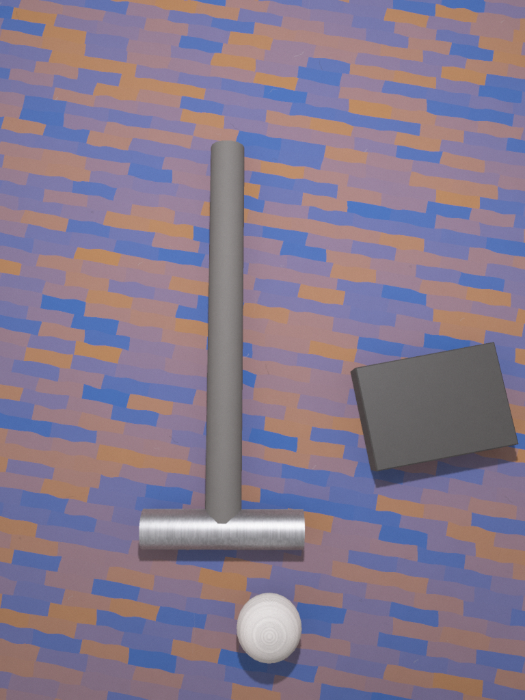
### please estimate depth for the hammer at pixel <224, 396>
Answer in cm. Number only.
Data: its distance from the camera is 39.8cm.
39.8

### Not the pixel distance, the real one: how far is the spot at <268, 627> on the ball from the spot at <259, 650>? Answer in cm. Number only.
1.4

